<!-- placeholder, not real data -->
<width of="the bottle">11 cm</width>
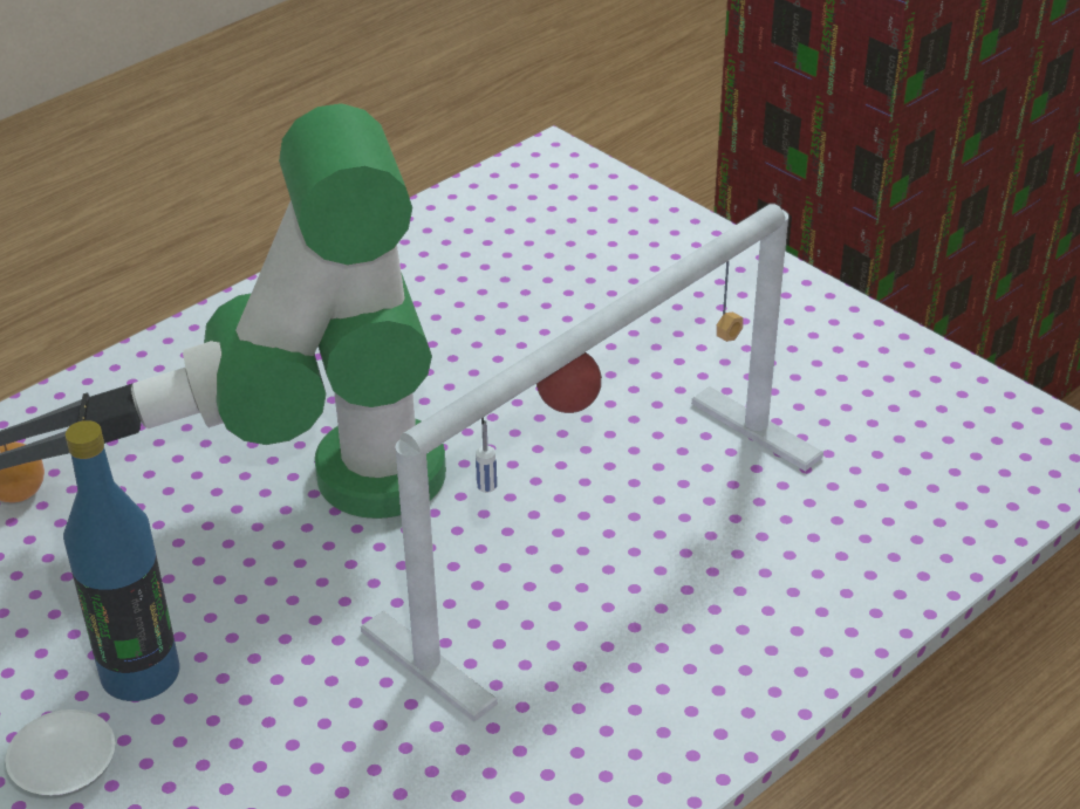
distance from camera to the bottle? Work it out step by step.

True size ≈ 7.4 cm
Opposite edges: (71, 569), (154, 551)
Apparent size = √((154 − 71)² + (569 − 551)²) = 85 px
Focal length ≈ 1770 px
Distance from the camera = focal length × true size / apparent size = 1770 × 7.4 / 85 = 154.1 cm
